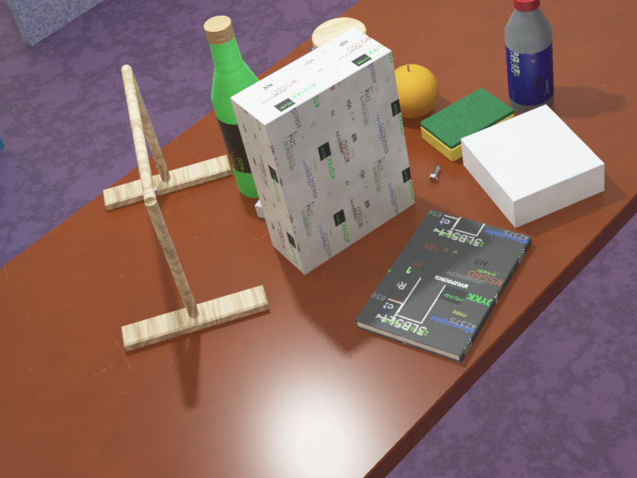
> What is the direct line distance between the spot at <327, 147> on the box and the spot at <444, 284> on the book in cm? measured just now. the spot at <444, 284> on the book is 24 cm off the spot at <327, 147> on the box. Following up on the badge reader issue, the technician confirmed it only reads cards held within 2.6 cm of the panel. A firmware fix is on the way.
24 cm
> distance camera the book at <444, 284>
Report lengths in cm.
144.7 cm
